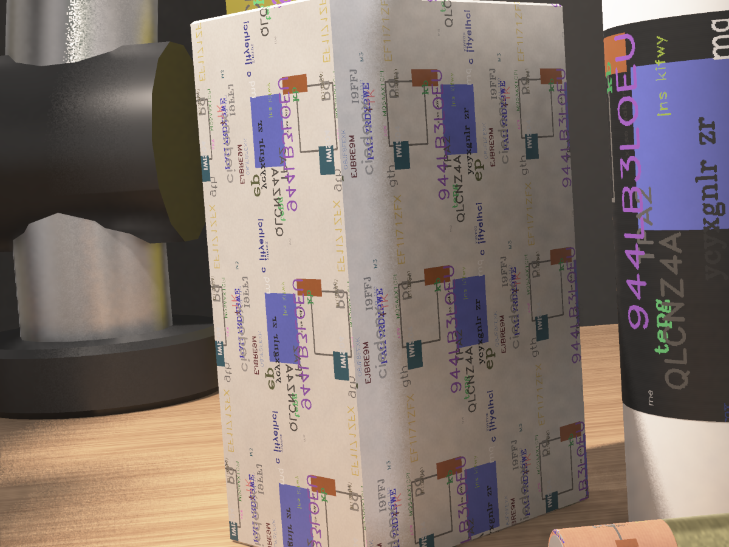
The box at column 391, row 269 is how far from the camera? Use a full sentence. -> The distance between the lens and the box at column 391, row 269 is 37.9 cm.
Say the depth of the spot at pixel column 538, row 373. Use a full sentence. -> Seen from the camera, the spot at pixel column 538, row 373 lies at a depth of 42.3 cm.
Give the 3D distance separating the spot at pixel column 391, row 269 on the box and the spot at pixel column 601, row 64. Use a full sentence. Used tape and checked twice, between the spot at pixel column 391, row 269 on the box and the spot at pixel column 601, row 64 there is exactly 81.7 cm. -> The Euclidean distance from the spot at pixel column 391, row 269 on the box to the spot at pixel column 601, row 64 measures 81.7 cm.
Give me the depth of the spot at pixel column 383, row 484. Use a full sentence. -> Measured from the camera, the spot at pixel column 383, row 484 is 38.7 cm away.
